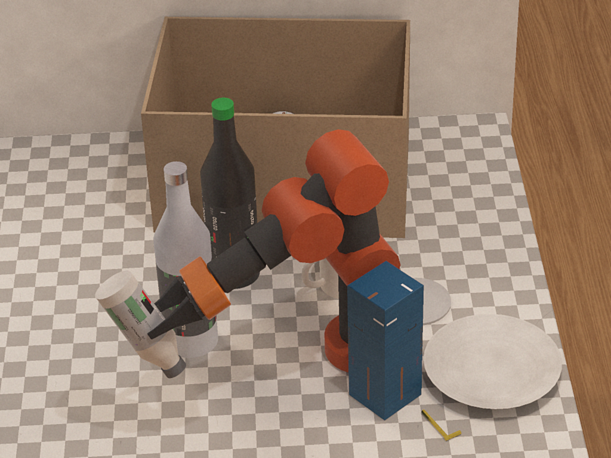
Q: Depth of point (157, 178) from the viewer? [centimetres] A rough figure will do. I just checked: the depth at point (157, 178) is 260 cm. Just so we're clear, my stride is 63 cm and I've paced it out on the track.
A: 260 cm
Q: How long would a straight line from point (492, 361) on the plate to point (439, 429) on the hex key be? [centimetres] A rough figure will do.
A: Around 15 cm
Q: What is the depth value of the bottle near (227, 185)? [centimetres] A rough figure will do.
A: Around 244 cm
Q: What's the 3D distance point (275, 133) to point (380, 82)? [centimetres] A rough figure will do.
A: Around 31 cm
